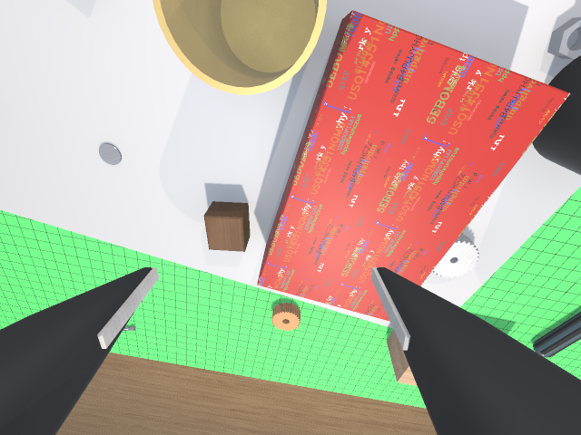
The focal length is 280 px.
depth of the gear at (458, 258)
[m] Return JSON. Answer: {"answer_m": 0.257}
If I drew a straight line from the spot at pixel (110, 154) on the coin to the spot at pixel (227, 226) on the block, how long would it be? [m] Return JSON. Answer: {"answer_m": 0.116}
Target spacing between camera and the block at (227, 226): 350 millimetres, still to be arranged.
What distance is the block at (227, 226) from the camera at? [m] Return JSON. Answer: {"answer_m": 0.237}
